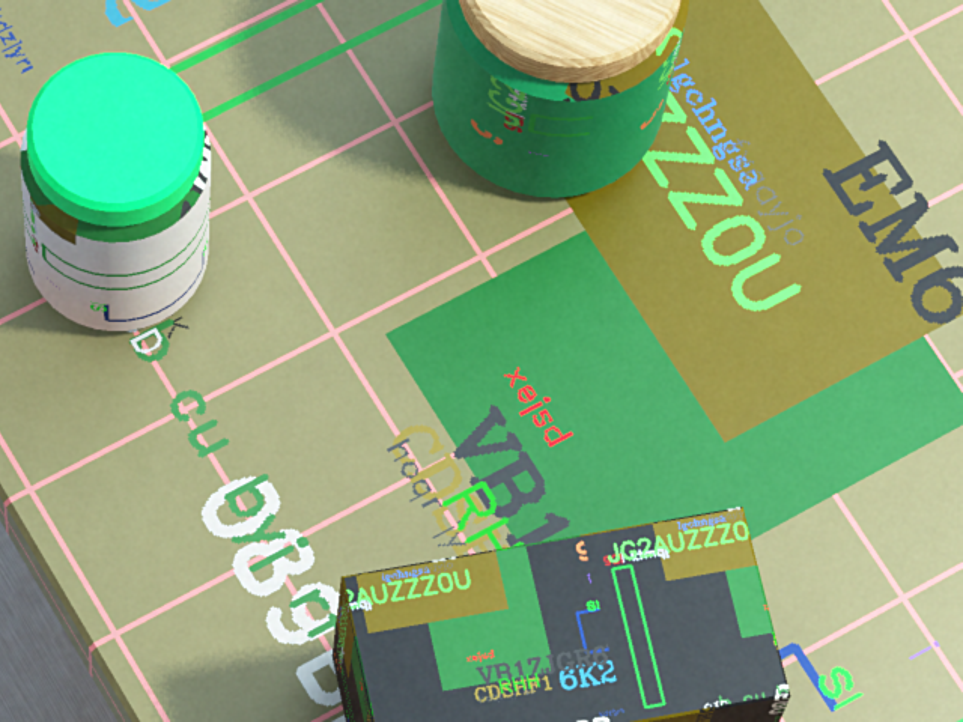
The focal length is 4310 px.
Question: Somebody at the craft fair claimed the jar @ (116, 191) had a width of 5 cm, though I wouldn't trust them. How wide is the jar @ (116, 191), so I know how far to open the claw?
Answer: ~6 cm

